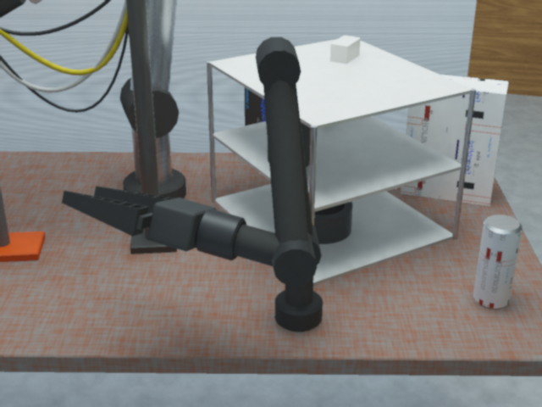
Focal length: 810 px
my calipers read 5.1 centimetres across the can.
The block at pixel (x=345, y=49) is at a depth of 133.3 centimetres.
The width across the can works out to 5.1 centimetres.
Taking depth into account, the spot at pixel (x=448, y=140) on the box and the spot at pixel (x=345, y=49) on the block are 25.7 centimetres apart.
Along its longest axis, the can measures 13.7 centimetres.
